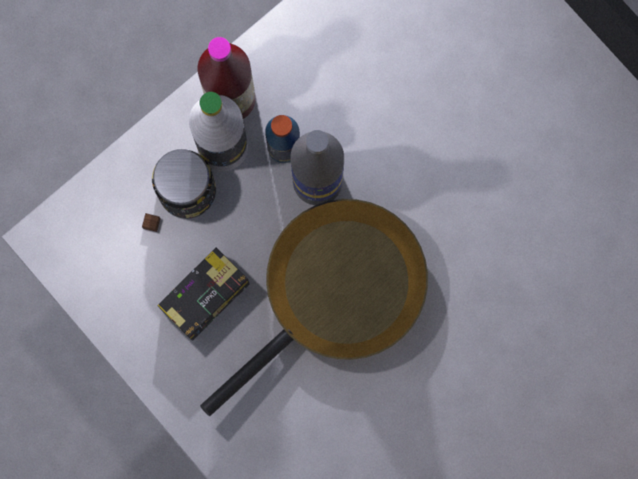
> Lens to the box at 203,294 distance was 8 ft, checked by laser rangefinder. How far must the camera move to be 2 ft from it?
6 ft.
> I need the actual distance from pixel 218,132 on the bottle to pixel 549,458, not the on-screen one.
Approx. 2 ft.
